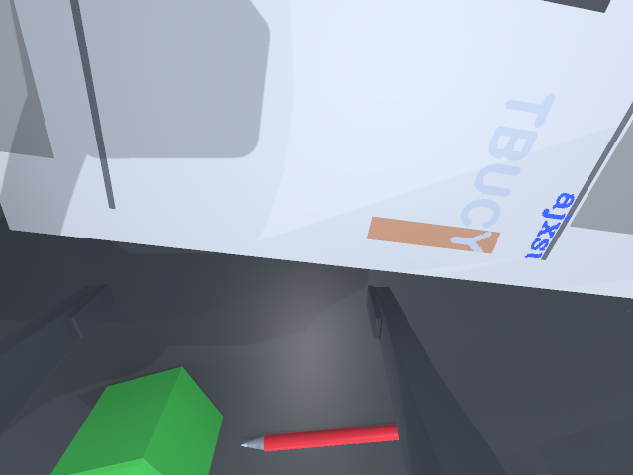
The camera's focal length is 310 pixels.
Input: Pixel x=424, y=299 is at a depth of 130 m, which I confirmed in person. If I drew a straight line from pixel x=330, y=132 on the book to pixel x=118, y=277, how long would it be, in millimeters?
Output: Roughly 102 millimeters.
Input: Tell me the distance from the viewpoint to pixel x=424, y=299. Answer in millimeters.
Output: Roughly 131 millimeters. The 130 m figure must have the wrong number or unit.
